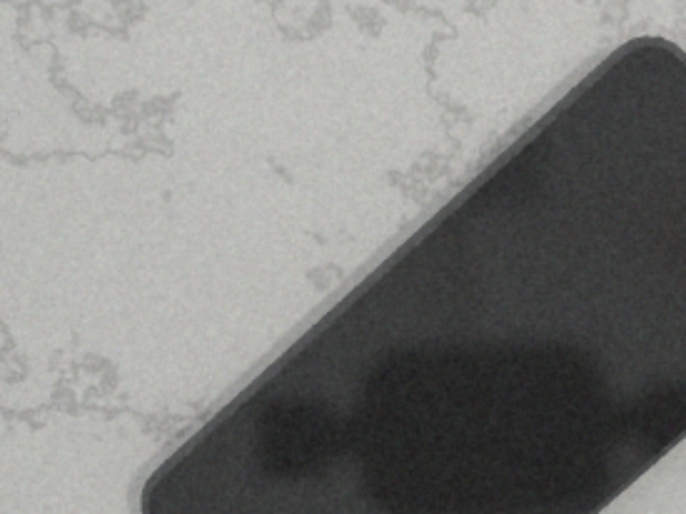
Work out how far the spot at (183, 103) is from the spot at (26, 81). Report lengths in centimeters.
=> My estimate is 2.8 cm.
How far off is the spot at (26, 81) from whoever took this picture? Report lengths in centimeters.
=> That's 19.1 cm.
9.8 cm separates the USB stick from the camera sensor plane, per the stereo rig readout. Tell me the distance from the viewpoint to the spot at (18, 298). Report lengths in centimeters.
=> About 19.5 cm.
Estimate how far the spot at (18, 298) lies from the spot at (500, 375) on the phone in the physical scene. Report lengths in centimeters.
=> 9.5 cm
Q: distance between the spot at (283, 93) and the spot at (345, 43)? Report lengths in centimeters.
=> It comes to 1.5 cm.
